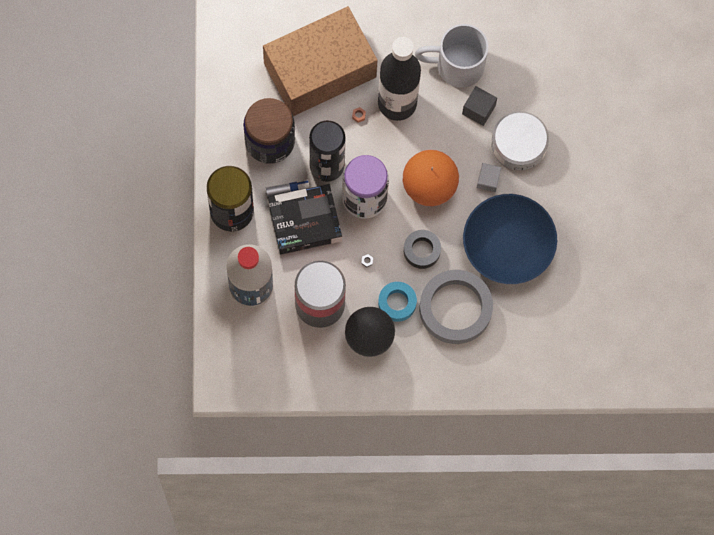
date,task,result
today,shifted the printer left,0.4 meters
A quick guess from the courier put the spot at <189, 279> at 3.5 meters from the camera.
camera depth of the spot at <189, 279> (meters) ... 4.2
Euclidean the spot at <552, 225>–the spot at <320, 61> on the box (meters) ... 0.4
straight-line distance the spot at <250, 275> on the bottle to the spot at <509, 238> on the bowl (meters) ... 0.4
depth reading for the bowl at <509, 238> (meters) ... 3.5
